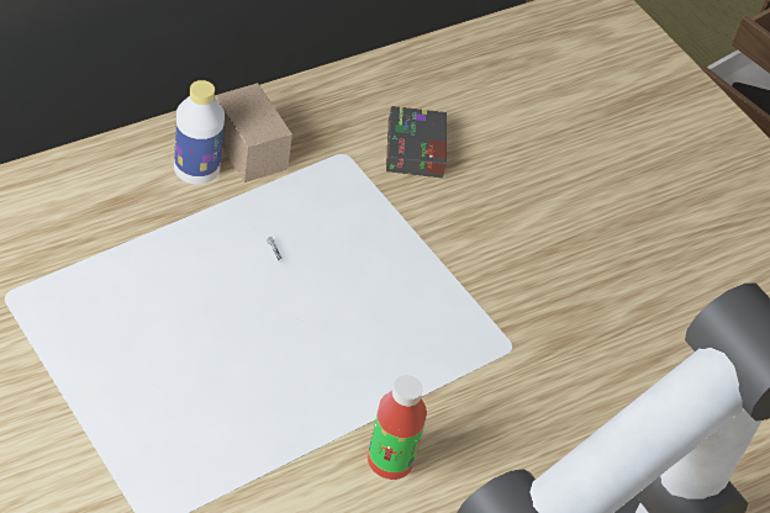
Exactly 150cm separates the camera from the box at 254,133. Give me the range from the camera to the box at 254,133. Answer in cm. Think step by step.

Depth ≈ 150.0 cm, as given
So the depth is 150.0 cm.
